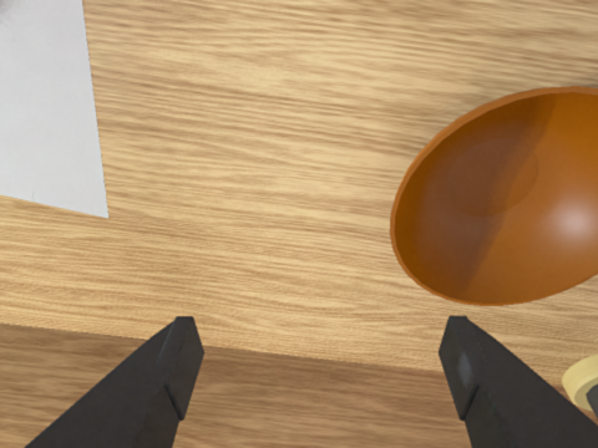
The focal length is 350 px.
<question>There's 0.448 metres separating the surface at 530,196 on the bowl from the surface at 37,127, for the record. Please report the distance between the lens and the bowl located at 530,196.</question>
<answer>Roughly 0.314 metres.</answer>
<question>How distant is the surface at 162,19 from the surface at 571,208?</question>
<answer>Roughly 0.367 metres.</answer>
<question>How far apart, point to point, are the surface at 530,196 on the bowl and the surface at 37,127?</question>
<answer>0.448 metres.</answer>
